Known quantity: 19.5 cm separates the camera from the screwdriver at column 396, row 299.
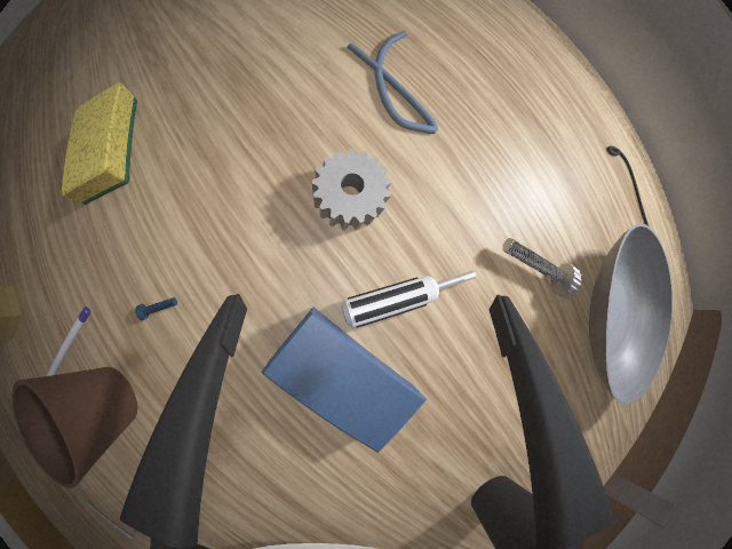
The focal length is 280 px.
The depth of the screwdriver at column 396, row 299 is 19.5 cm.
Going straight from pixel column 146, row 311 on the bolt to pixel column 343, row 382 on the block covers 16.7 cm.
